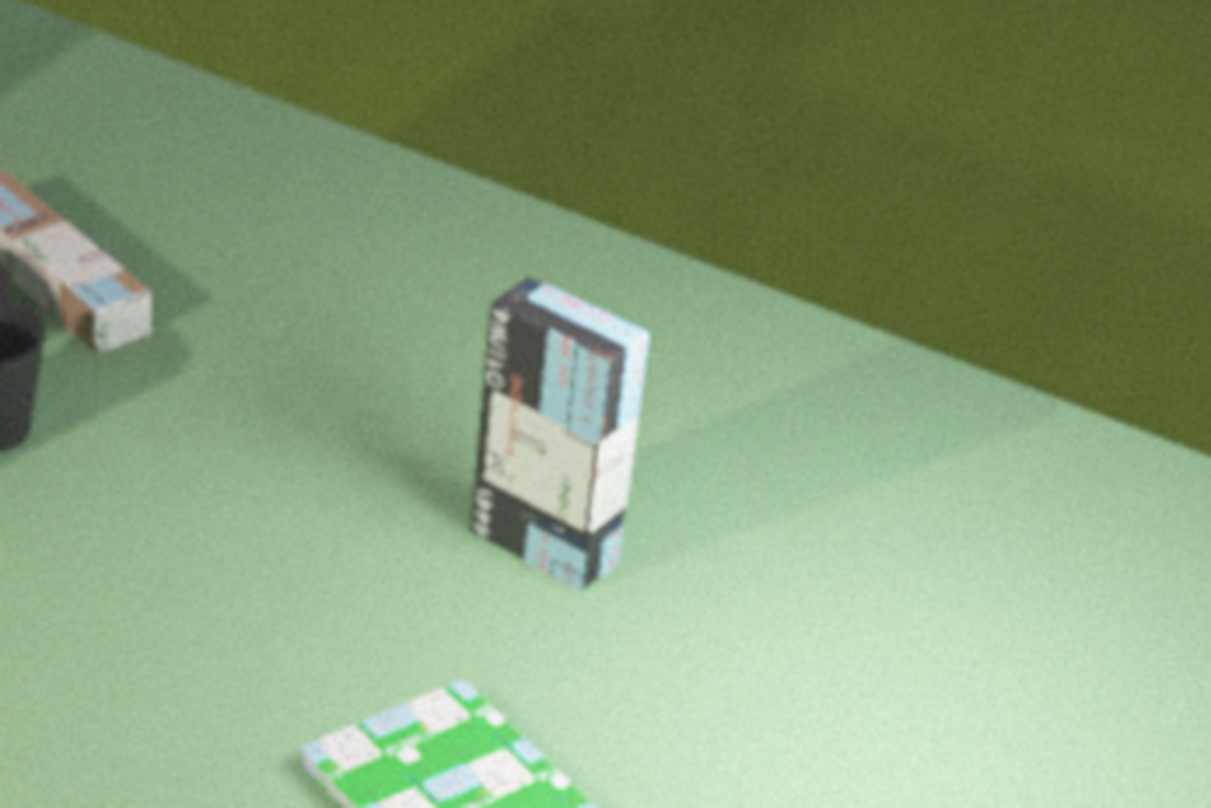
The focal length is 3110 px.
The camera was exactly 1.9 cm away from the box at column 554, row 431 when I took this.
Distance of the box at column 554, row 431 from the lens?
It looks closer to 1.88 metres, so I'd double-check that 1.9 cm.

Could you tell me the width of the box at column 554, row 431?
~0.1 metres.

